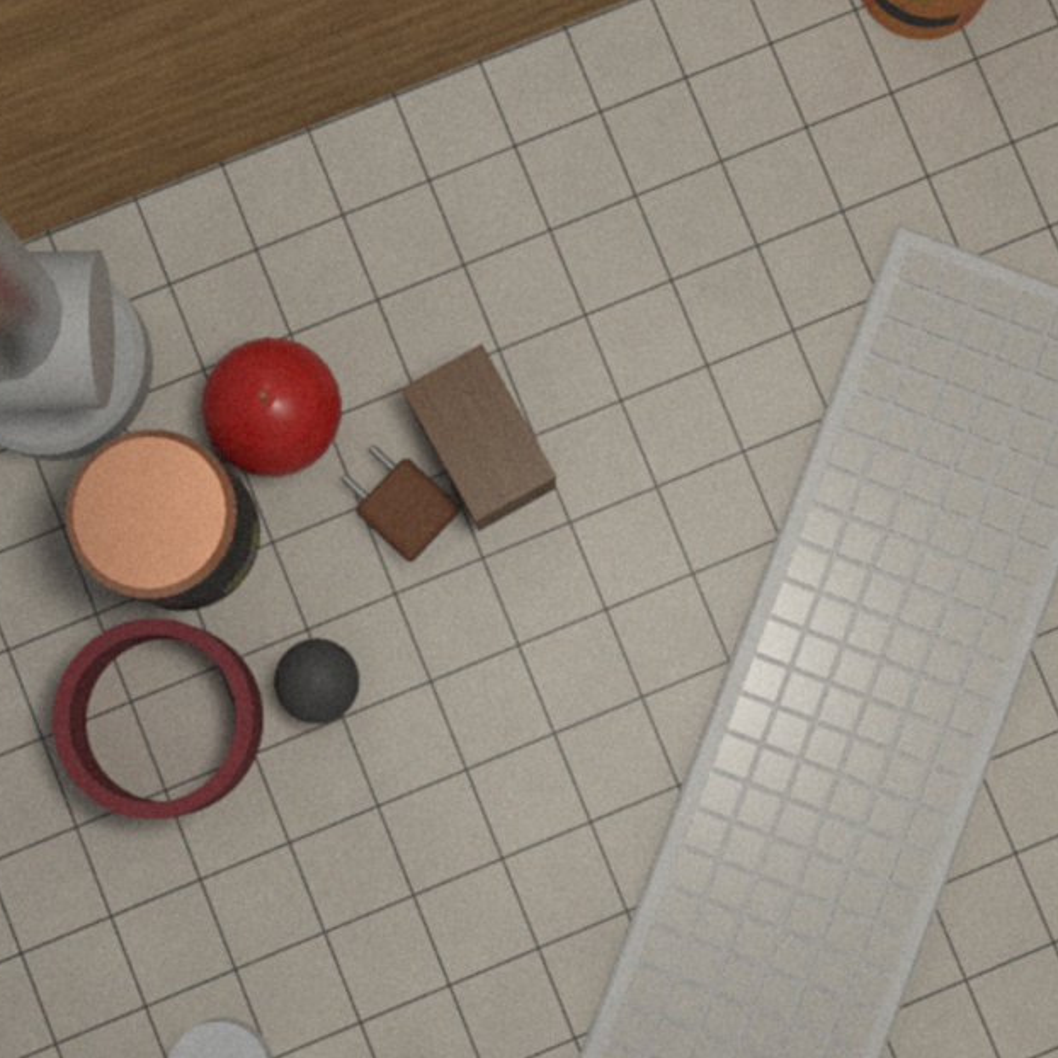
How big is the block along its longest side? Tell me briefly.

Around 2.9 inches long.

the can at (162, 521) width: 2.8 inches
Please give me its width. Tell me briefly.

2.8 inches wide.

